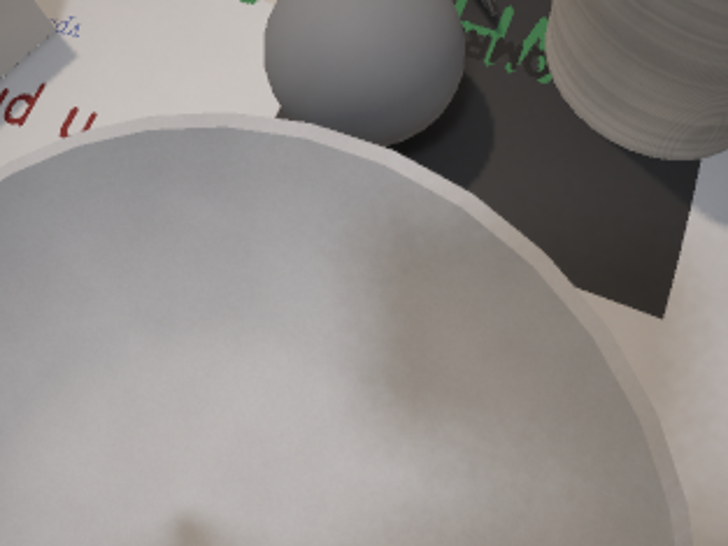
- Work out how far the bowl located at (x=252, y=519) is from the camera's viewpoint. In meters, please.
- 0.134 metres
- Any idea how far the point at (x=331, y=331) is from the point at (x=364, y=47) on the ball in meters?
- 0.054 metres
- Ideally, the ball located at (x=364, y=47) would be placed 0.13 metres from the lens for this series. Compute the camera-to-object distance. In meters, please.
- 0.124 metres
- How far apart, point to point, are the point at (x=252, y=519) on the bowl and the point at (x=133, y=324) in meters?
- 0.047 metres
